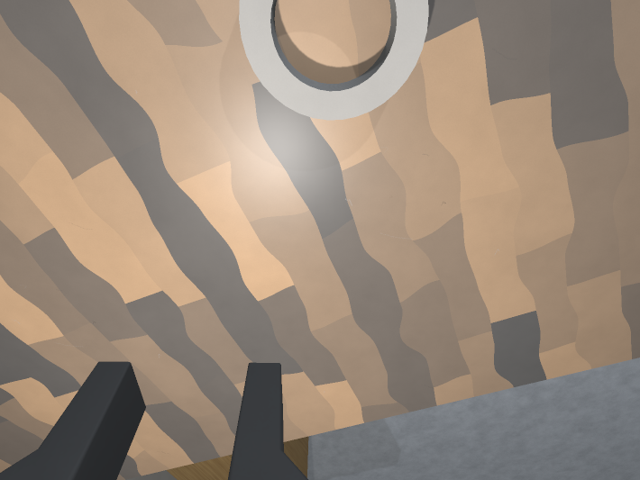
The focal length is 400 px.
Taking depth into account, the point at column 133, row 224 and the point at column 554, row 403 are 74.6 inches apart.
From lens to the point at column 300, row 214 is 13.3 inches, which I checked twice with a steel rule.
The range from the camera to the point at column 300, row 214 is 13.3 inches.
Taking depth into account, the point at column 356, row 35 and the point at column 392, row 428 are 71.6 inches apart.
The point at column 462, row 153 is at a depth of 12.1 inches.
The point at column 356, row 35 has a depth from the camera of 10.5 inches.
